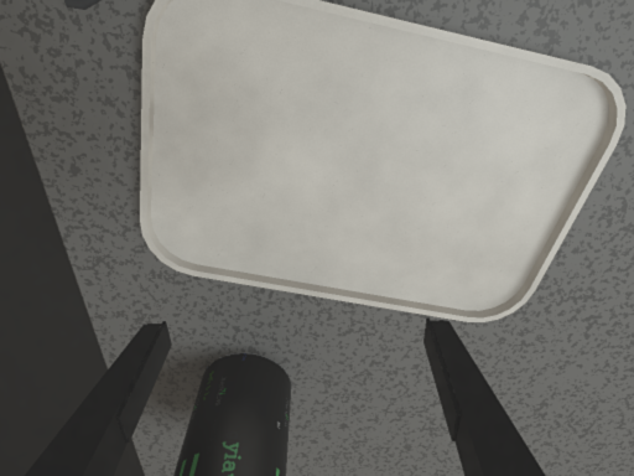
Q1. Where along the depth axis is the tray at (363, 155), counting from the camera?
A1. Measured from the camera, the tray at (363, 155) is 266 mm away.

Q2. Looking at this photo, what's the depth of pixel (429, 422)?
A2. The camera is separated from pixel (429, 422) by 390 mm.

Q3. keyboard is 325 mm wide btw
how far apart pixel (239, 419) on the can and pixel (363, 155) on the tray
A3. As the crow flies, pixel (239, 419) on the can to pixel (363, 155) on the tray is 190 mm.

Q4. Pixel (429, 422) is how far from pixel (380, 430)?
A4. As the crow flies, pixel (380, 430) to pixel (429, 422) is 44 mm.

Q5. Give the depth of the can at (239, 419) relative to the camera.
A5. The distance between the lens and the can at (239, 419) is 289 mm.

